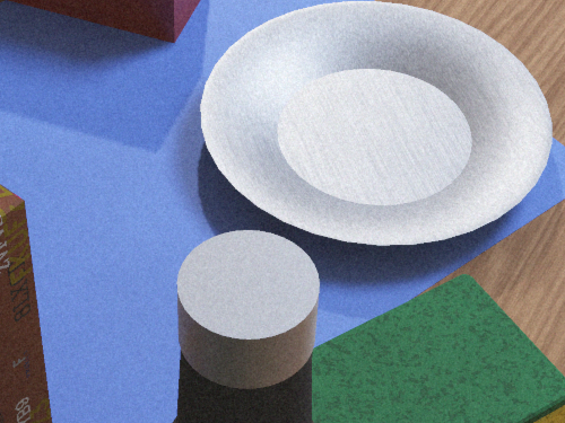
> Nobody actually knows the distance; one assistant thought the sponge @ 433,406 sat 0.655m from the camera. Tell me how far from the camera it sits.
0.544m.
